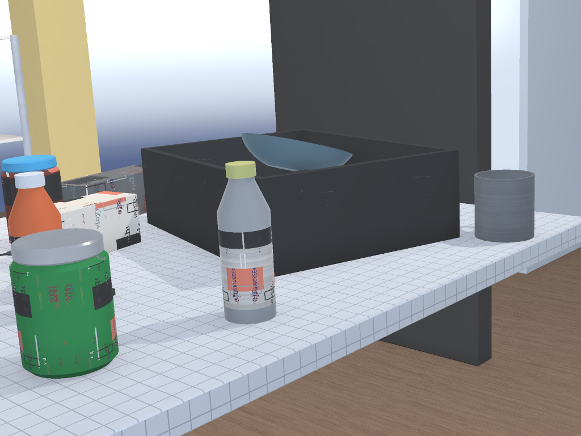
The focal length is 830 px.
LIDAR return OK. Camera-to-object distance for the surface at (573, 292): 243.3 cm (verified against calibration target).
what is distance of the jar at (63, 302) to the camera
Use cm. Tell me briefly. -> It's 51.3 cm away.
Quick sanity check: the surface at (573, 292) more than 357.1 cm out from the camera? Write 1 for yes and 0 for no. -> 0
